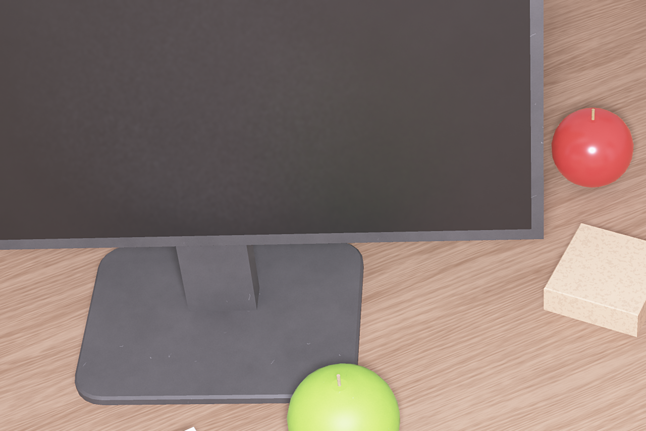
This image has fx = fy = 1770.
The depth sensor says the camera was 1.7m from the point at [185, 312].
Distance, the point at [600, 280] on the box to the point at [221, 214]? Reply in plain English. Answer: It comes to 0.36m.
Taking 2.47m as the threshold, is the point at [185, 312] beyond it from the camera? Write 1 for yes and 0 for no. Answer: 0
